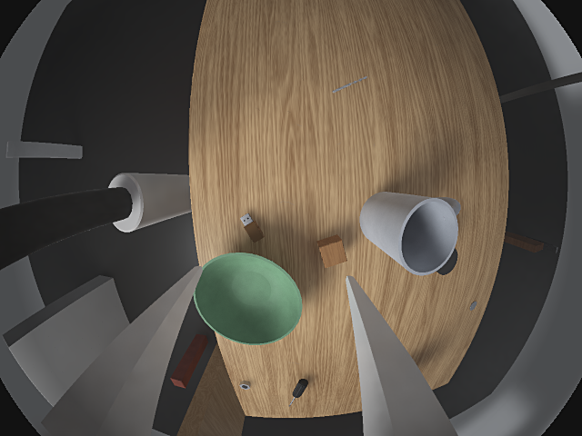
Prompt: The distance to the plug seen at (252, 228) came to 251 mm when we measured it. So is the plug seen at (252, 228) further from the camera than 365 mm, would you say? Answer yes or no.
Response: No.

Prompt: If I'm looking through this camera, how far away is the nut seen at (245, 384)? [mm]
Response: That's 301 mm.

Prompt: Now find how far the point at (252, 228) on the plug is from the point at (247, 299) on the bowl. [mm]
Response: I get 105 mm.

